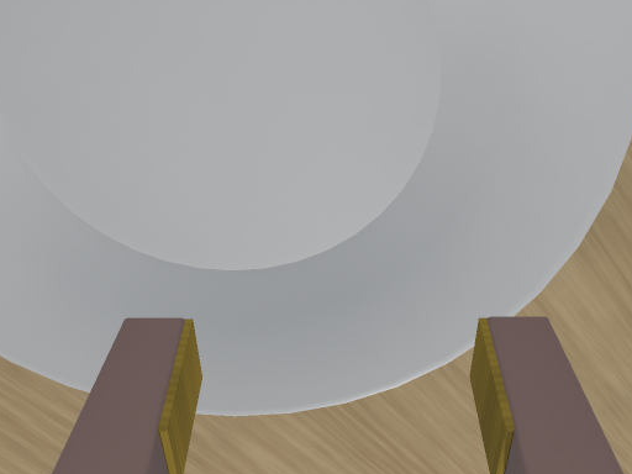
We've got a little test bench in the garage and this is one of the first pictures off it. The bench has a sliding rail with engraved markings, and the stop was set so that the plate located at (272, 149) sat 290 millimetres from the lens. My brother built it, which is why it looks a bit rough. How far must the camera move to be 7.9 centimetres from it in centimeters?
21.1 centimetres
